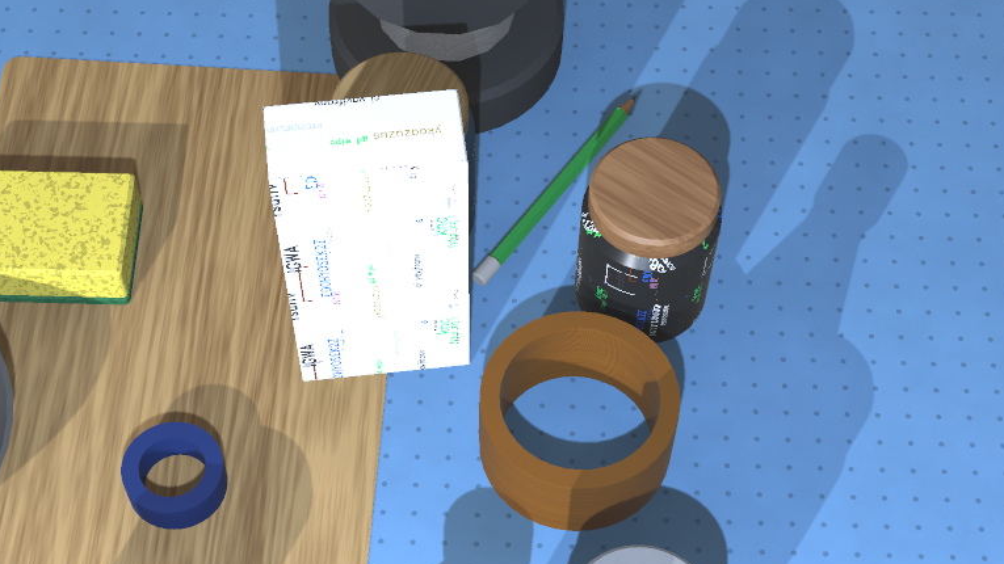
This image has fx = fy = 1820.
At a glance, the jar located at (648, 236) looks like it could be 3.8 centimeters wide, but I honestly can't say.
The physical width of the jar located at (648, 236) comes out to 6.5 centimeters.
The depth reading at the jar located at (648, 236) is 84.7 centimeters.
